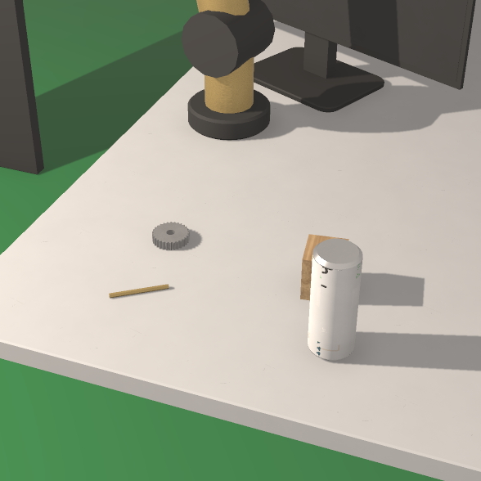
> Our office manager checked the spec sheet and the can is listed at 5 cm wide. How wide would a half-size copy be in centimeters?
It works out to 2.5 cm.
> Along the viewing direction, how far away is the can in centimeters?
91.1 cm from the camera.
